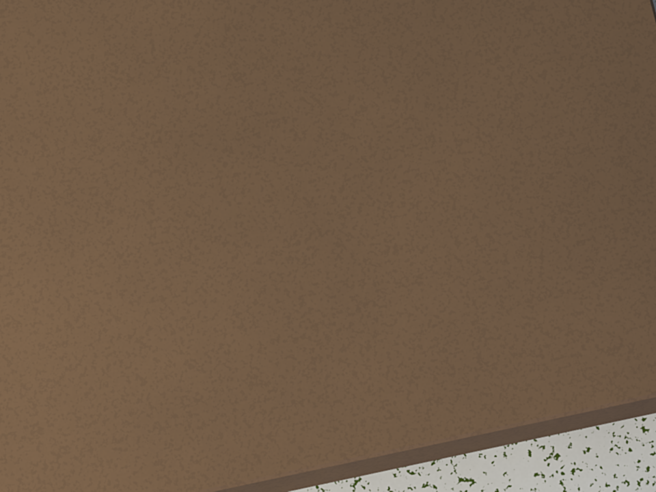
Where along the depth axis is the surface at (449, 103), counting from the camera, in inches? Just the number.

21.6

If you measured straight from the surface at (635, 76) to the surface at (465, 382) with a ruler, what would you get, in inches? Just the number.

3.2

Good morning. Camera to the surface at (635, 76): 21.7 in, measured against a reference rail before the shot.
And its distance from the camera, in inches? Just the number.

21.7

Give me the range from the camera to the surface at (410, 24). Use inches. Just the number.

21.8

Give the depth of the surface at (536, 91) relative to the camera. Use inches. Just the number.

21.7

